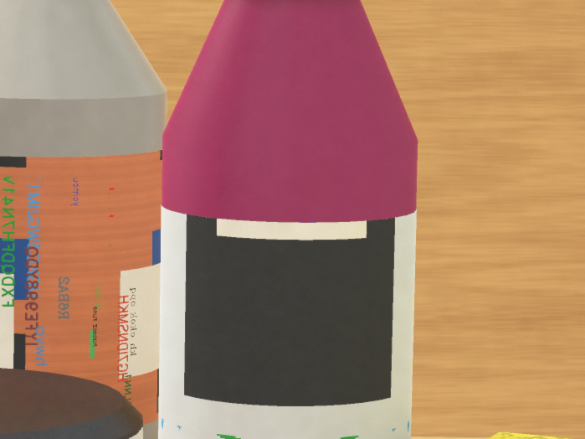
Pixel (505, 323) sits 2992 millimeters from the camera.
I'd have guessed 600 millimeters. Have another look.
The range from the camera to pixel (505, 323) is 2992 millimeters.
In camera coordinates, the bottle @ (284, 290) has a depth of 511 millimeters.
